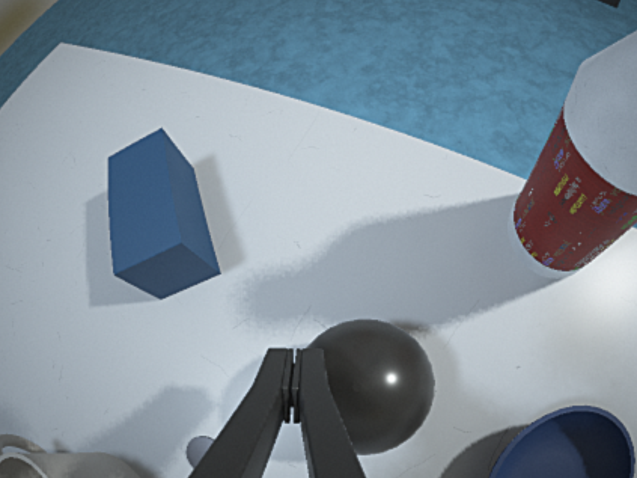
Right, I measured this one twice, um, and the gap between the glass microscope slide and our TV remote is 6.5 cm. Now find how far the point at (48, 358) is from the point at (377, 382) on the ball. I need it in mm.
277
